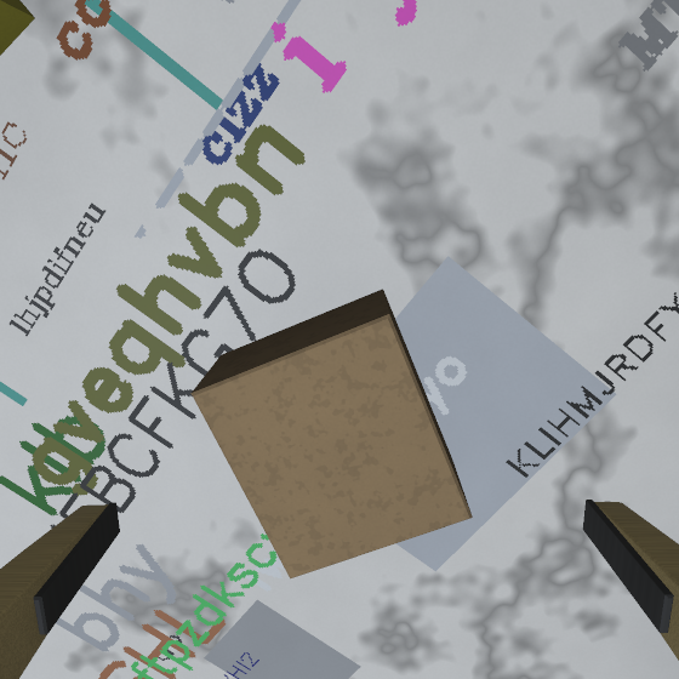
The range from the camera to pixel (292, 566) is 16 cm.
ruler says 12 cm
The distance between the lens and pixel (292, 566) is 12 cm.
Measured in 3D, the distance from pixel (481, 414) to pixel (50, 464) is 12 cm.
